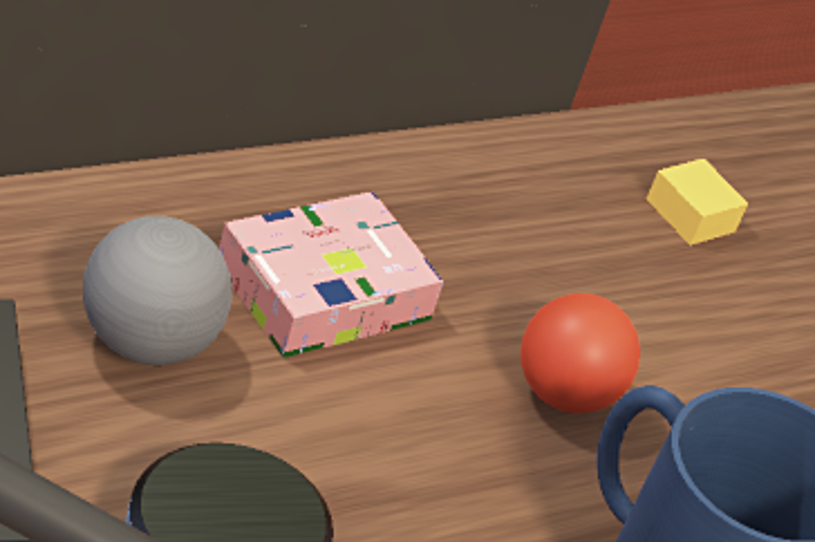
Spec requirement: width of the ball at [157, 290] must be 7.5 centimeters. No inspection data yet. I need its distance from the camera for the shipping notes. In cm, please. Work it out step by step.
Real span ~ 6.4 cm
Edge pixels: (83, 290), (229, 290)
Apparent span = 229 - 83 = 146 px
Focal length ~ 1970 px
Depth = focal length * real span / apparent span = 1970 * 6.4 / 146 = 86.4 cm
